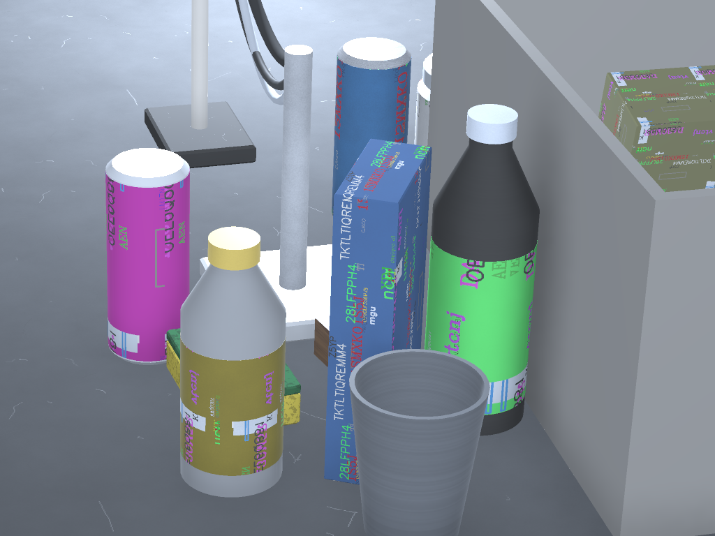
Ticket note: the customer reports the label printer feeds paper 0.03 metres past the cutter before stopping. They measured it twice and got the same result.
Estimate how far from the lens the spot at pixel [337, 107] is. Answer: Approximately 1.64 metres.
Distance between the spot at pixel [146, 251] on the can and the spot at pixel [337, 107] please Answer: I'd say 0.25 metres.
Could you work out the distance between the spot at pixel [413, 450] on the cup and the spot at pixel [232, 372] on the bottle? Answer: My estimate is 0.12 metres.
